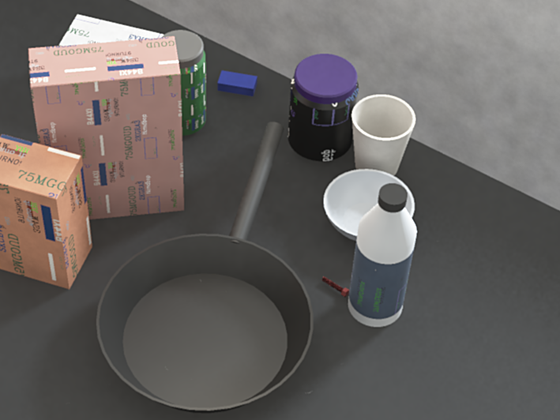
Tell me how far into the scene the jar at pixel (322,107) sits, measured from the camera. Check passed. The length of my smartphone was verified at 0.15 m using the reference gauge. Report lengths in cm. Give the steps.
True size ≈ 7.6 cm
Edge pixels: (290, 105), (352, 109)
Apparent size = sqrt((352 - 290)^2 + (109 - 105)^2) = 62 px
Focal length ≈ 1310 px
Distance from the camera = focal length * true size / apparent size = 1310 * 7.6 / 62 = 160.6 cm
